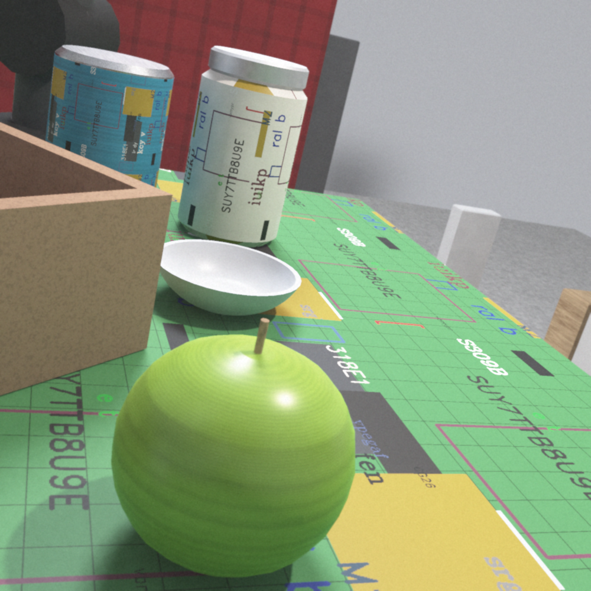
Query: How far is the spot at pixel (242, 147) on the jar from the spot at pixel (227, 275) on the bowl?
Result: My estimate is 9.9 cm.
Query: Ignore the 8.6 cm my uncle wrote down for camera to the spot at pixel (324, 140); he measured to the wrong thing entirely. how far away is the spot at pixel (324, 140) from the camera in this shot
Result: I'd estimate 271.3 cm.
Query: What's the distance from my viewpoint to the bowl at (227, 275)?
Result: Its depth is about 44.1 cm.
